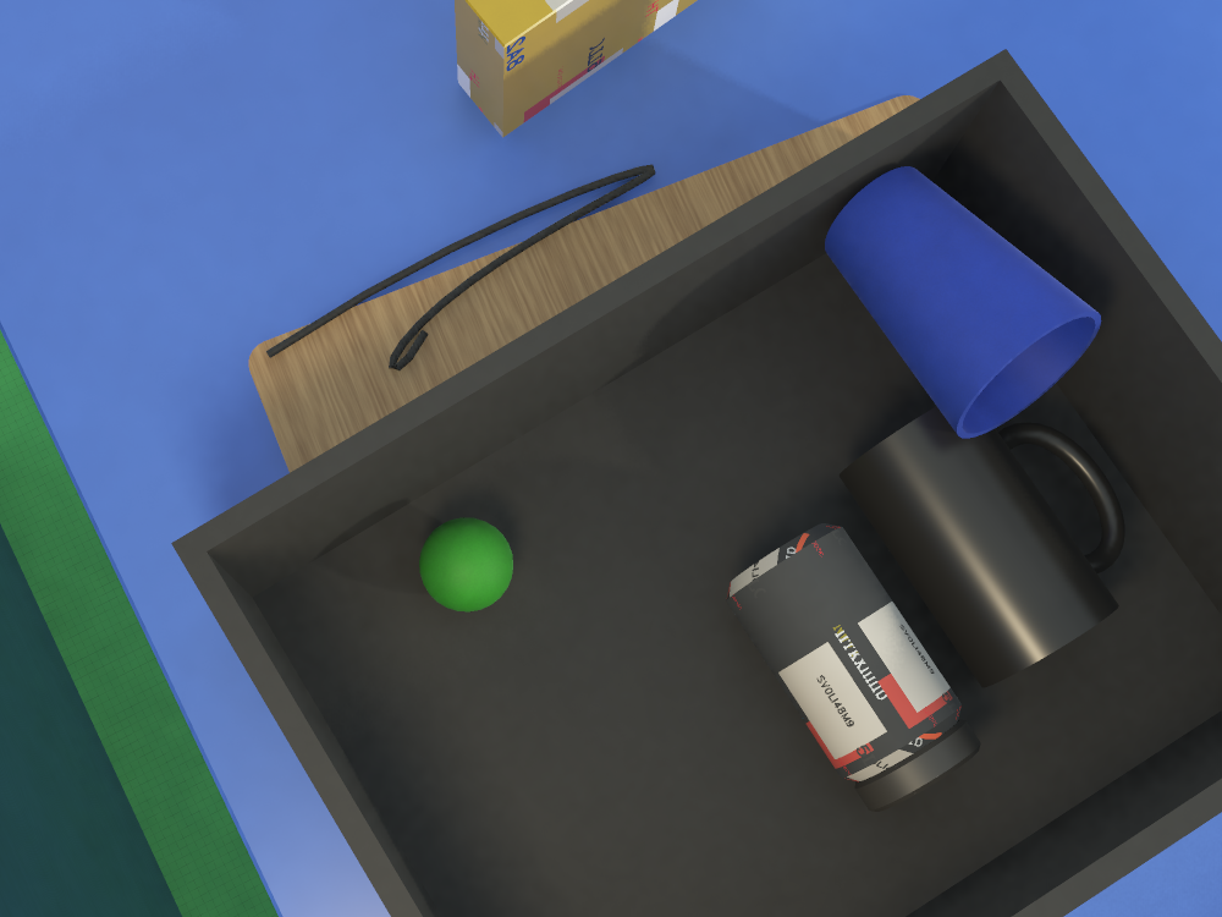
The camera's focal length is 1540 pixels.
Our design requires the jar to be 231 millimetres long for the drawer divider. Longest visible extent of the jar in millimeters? 117
